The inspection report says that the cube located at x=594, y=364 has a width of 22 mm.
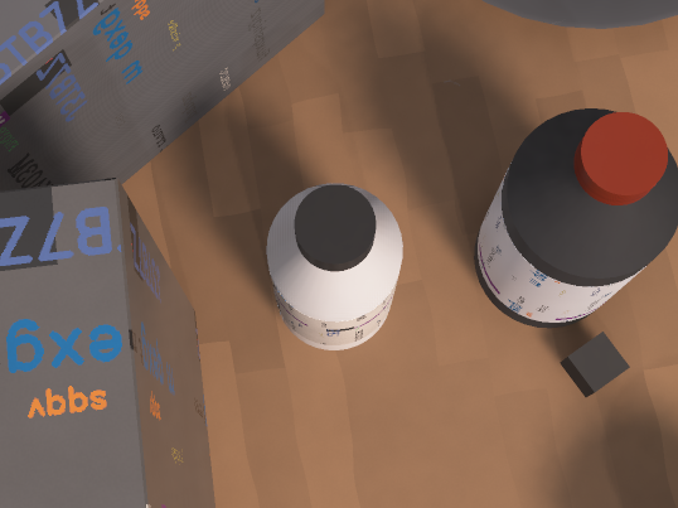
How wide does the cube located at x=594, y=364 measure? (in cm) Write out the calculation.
Actual size = 2.2 cm, as given
No estimate is needed, so the answer is 2.2 cm.
